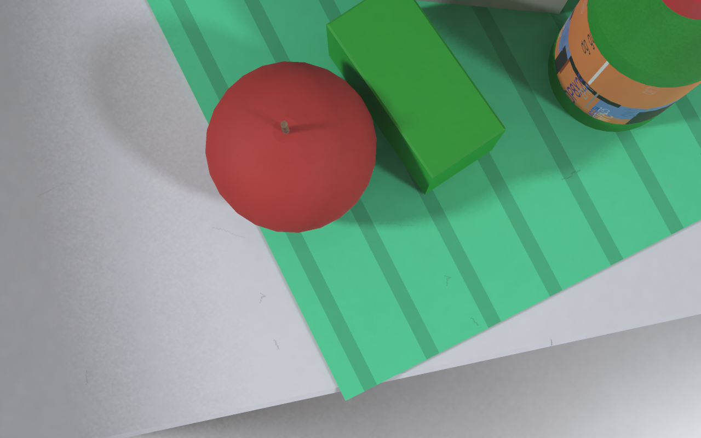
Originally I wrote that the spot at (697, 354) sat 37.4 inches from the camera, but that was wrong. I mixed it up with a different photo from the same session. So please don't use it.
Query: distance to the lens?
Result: Maybe 42.1 inches.
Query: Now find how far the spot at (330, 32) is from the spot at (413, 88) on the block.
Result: approx 1.5 inches
